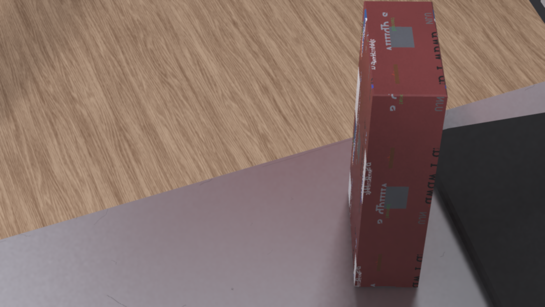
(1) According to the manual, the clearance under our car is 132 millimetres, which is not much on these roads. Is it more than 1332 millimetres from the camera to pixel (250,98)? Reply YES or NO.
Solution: YES
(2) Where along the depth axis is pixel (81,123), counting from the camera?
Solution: 1866 millimetres
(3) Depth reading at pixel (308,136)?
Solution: 1850 millimetres
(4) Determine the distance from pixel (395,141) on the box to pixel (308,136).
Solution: 1207 millimetres
